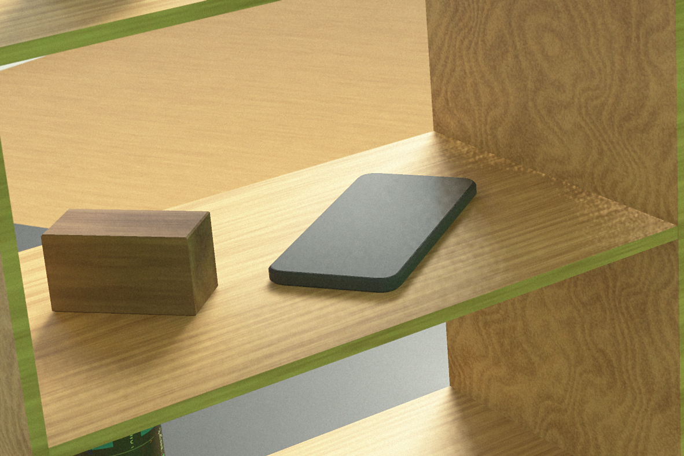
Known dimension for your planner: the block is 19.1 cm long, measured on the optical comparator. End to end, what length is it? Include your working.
True size ≈ 19.1 cm, as given
So the length is 19.1 cm.
